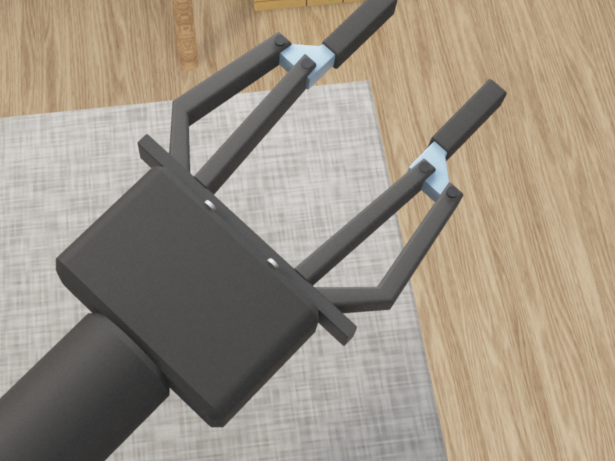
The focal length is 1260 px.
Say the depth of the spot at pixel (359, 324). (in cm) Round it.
Around 62 centimeters.

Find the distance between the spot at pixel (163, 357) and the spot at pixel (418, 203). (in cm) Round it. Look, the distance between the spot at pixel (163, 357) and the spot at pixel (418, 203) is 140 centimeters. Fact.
140 centimeters.

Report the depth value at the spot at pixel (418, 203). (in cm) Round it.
Around 189 centimeters.

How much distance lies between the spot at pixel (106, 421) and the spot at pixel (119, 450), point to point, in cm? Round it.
Around 13 centimeters.

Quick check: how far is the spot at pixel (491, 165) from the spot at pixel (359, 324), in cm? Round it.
Around 129 centimeters.

